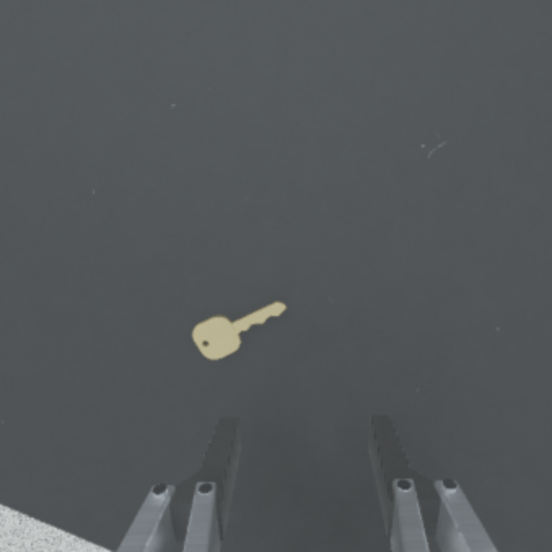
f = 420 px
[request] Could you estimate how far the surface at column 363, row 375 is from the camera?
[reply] About 252 mm.
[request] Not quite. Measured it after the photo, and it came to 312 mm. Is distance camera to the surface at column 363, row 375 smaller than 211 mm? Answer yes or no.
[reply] No.
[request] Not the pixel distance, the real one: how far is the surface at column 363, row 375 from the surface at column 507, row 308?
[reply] About 117 mm.
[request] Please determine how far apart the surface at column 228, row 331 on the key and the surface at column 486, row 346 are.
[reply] About 193 mm.
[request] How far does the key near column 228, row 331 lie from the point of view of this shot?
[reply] About 301 mm.
